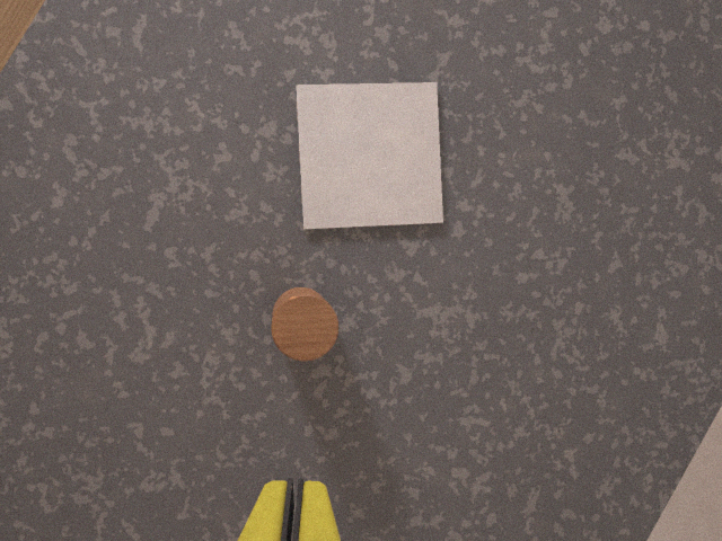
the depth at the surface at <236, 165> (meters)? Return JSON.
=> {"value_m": 0.398}
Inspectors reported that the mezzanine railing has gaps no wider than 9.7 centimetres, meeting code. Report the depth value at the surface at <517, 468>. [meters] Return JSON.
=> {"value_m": 0.427}
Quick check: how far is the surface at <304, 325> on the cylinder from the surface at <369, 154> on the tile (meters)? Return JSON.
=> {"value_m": 0.126}
